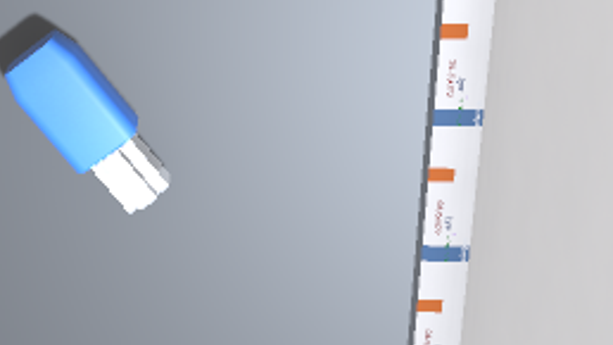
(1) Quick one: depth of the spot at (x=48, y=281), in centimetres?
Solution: 27.6 cm
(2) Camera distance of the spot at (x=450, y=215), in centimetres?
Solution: 121 cm
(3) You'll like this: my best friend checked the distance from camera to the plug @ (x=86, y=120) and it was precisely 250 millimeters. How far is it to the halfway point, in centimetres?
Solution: 12.5 cm
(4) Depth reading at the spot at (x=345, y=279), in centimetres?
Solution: 28.6 cm
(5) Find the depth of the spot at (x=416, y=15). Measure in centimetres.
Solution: 26.1 cm
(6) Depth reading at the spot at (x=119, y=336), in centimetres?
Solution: 28.7 cm
